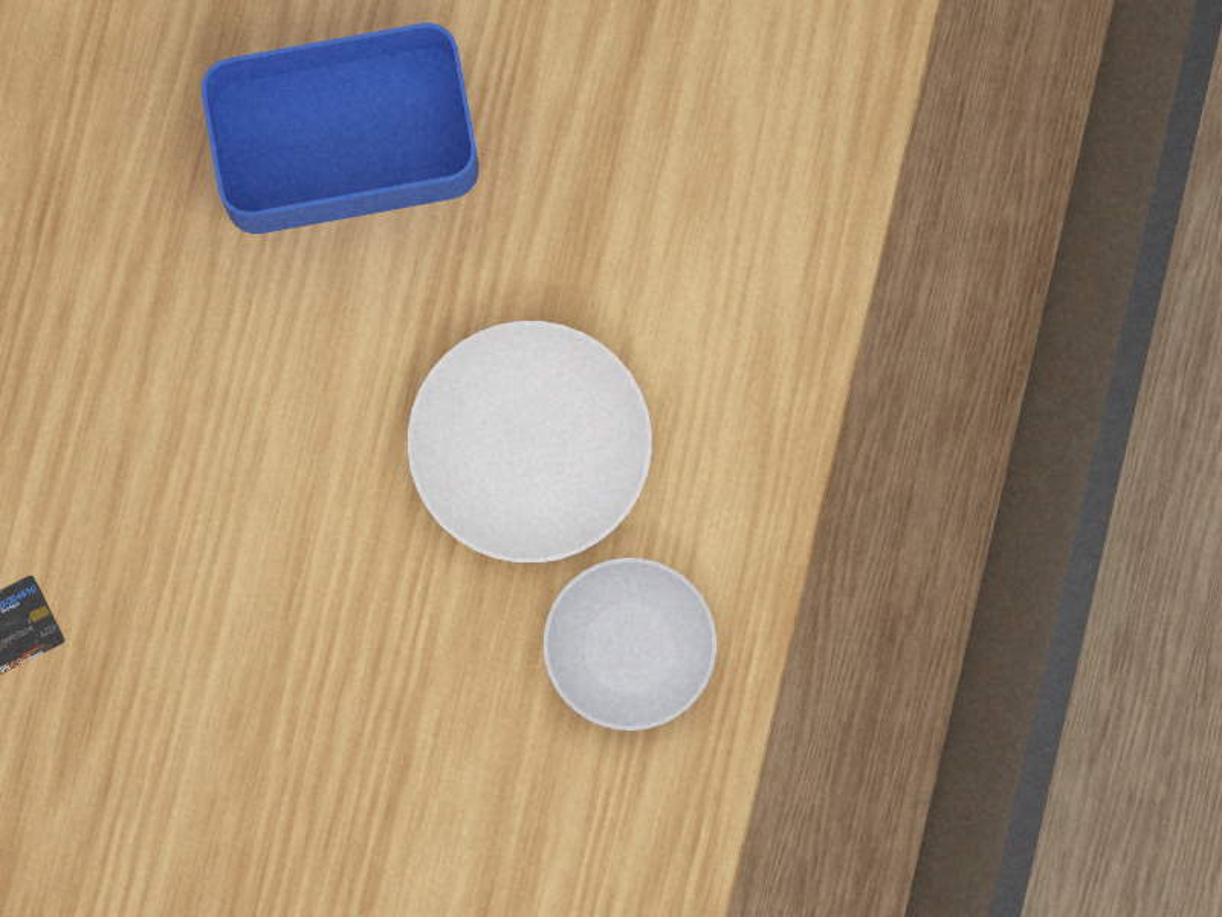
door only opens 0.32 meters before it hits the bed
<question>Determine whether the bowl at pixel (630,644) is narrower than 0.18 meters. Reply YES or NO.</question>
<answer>YES.</answer>
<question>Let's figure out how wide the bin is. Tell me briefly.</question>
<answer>The width across the bin works out to 0.12 meters.</answer>
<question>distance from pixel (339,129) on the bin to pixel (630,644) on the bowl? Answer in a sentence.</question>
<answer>As the crow flies, pixel (339,129) on the bin to pixel (630,644) on the bowl is 0.42 meters.</answer>
